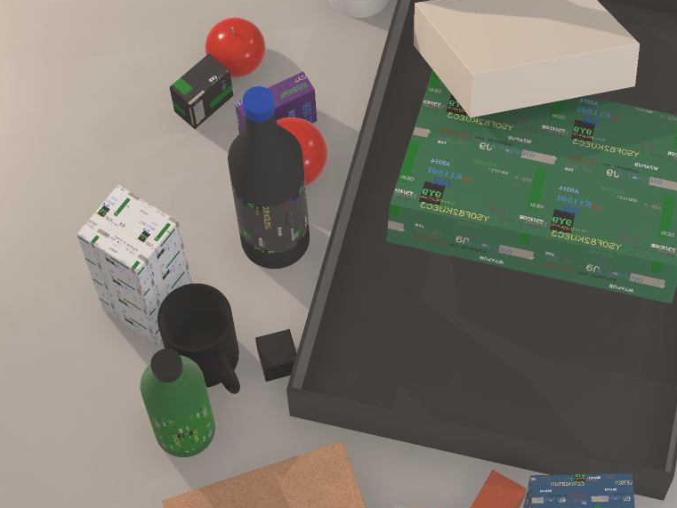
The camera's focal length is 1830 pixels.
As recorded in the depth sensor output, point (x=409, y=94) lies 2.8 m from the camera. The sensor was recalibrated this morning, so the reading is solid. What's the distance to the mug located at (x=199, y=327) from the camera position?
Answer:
2.64 m
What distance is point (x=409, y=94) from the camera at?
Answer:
2.8 m
